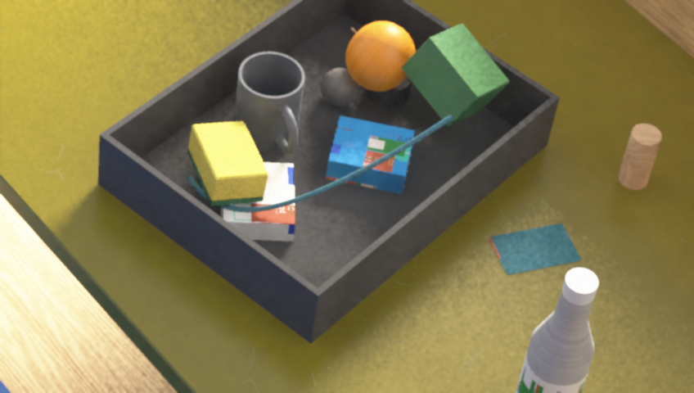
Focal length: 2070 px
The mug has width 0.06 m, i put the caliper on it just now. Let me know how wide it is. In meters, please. 0.06
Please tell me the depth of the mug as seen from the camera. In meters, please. 1.9
